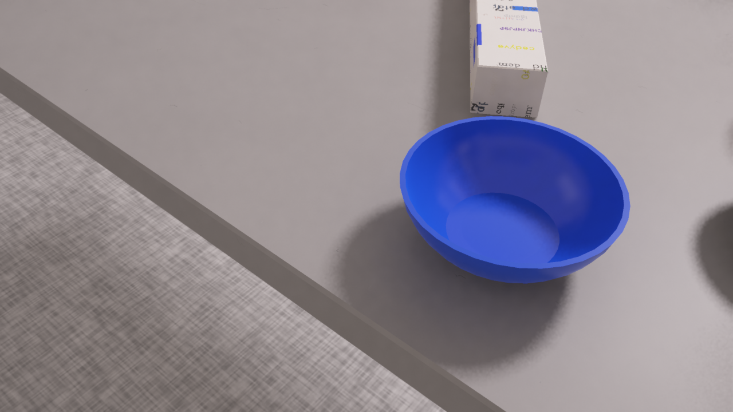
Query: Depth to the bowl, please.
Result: approximately 38.3 cm
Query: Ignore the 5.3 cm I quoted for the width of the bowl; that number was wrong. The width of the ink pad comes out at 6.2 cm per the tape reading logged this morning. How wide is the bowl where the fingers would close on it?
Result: approximately 11.3 cm
